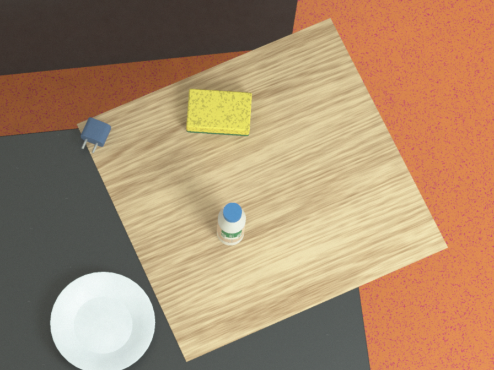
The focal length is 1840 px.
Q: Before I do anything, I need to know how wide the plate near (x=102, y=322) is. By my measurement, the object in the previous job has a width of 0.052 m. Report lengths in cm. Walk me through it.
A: Distance ≈ 296.9 cm
Endpoints: (66, 359), (139, 286)
Size in pixels = √((139 - 66)² + (359 - 286)²) = 103 px
Physical size = distance × size in pixels / focal length = 296.9 × 103 / 1840 = 16.6 cm
